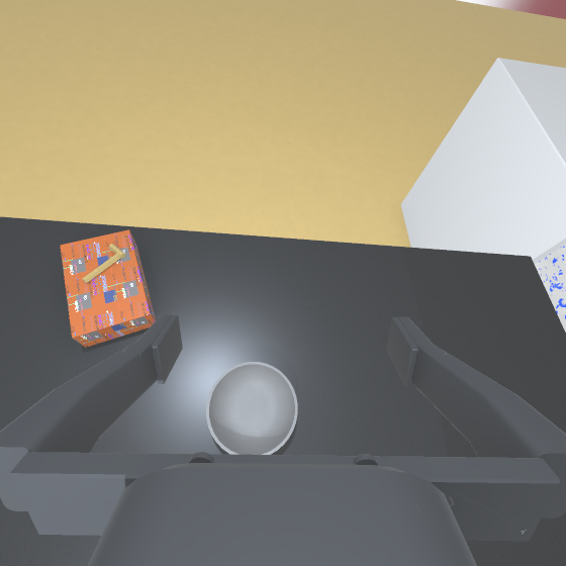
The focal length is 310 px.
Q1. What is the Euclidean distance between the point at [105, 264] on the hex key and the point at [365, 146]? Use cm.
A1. 209.9cm

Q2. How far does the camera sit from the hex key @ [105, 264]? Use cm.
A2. 37.6cm

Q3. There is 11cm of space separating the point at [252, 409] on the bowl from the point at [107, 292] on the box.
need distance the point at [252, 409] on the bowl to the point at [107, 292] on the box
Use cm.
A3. 11cm

